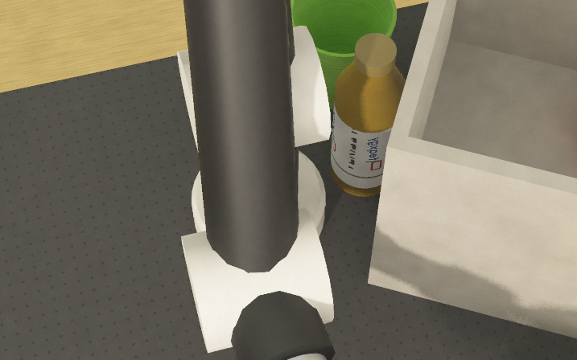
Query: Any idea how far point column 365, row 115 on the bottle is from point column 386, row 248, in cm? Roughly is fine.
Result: 10 cm
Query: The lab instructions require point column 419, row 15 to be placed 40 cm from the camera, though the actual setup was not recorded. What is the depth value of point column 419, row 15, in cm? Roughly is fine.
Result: 107 cm
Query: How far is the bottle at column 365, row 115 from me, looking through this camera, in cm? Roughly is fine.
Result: 88 cm
